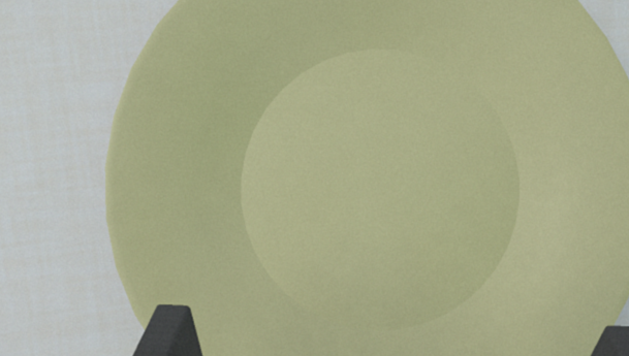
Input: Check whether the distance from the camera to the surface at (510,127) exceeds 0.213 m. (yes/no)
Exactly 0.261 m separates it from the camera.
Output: Yes.
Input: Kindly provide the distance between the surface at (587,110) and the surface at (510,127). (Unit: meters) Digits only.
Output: 0.04
